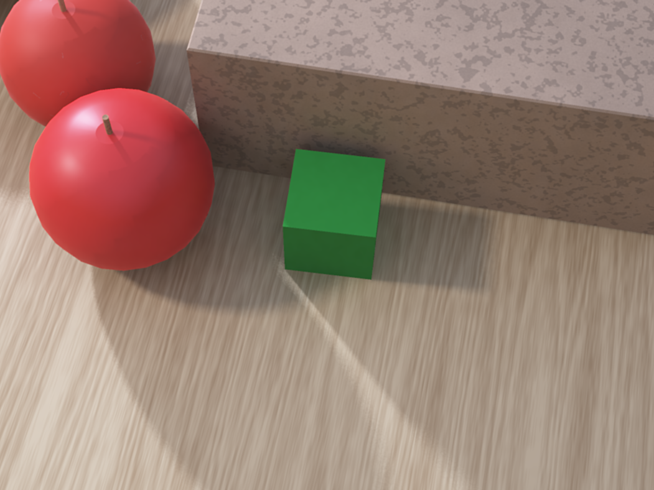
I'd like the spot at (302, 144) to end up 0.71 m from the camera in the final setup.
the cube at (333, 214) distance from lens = 0.45 m
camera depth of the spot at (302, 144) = 0.48 m
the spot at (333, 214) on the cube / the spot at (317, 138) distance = 0.04 m
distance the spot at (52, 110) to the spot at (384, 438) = 0.2 m
